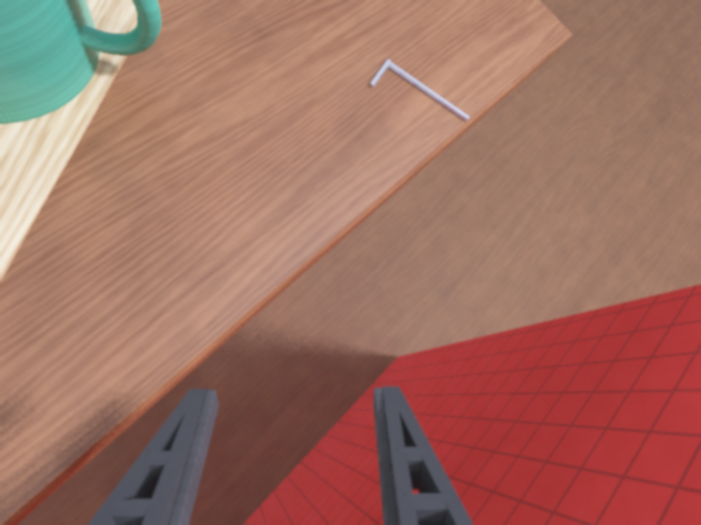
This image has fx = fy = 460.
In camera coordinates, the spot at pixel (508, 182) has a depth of 1364 mm.
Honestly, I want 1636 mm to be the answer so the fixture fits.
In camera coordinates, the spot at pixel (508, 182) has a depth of 1364 mm.
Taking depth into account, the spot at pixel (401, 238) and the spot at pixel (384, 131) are 952 mm apart.
